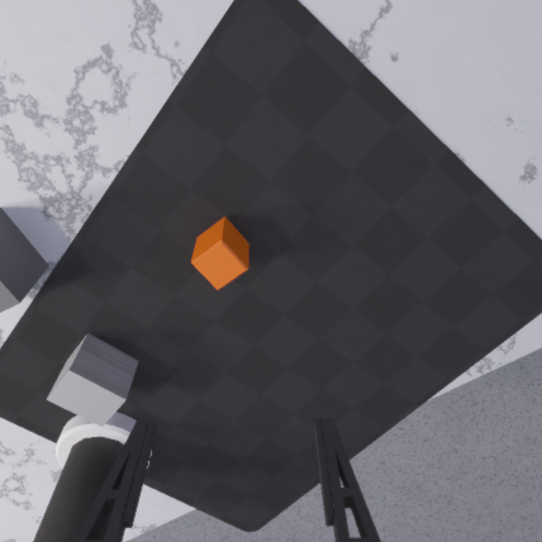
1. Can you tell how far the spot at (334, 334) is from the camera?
42.1 cm.
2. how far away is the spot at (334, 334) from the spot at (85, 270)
21.5 cm.
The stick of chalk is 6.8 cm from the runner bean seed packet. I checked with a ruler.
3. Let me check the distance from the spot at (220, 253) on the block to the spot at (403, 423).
119.4 cm.
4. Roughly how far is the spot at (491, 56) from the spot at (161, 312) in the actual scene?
30.4 cm.
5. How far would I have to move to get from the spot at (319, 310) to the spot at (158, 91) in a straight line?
20.9 cm.
